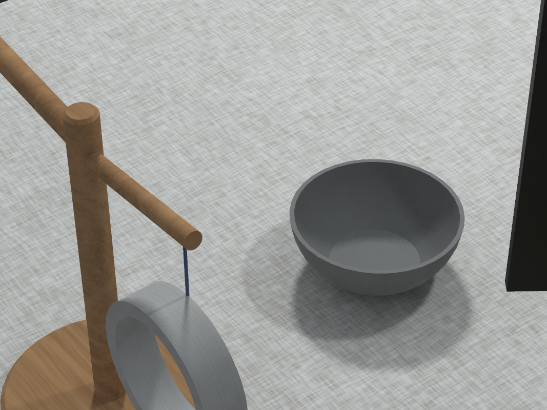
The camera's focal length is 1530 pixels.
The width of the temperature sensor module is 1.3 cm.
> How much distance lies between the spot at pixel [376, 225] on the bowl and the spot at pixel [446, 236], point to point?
5.6 cm
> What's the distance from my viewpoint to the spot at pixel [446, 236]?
101.3 cm
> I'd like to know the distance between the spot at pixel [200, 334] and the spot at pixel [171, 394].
8.5 cm
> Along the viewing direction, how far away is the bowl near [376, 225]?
104.8 cm
